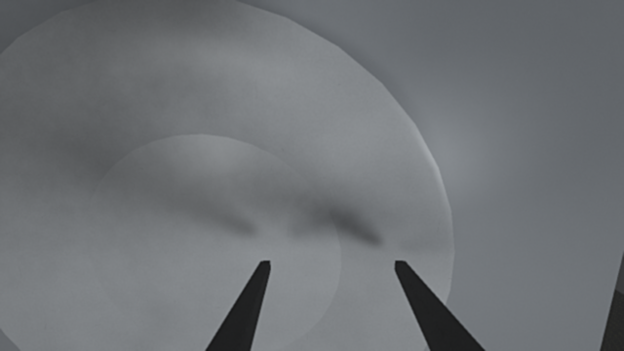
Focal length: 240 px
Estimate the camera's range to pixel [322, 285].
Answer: about 4.9 inches
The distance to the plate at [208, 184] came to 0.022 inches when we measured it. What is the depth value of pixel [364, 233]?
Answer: about 4.4 inches
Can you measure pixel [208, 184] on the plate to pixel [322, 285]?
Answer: about 3 inches
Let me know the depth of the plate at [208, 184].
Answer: It looks closer to 4.4 inches, so I'd double-check that 0.022 inches.
